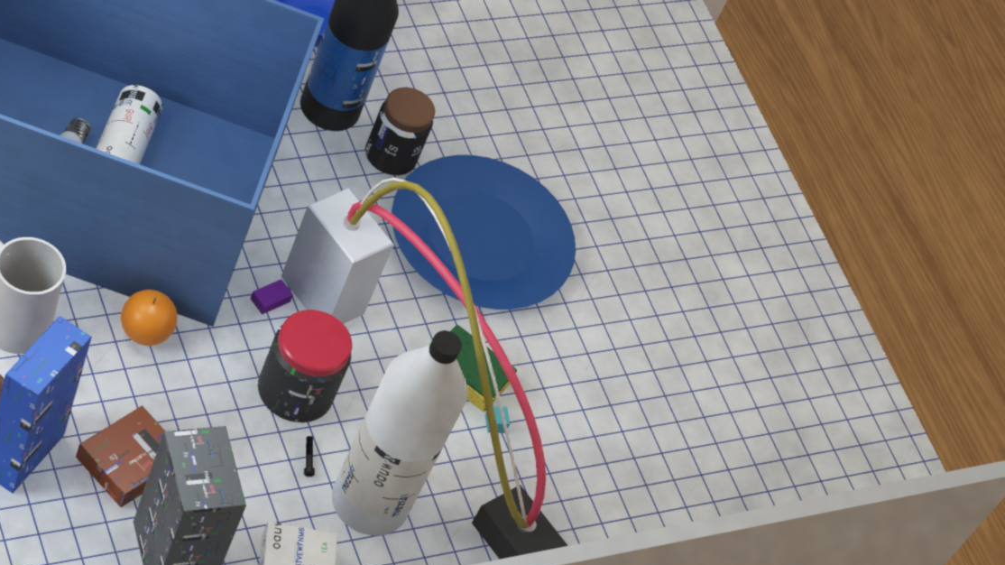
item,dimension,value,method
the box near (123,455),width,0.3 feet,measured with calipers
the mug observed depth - 8.3 feet.
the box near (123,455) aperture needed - 0.3 feet.
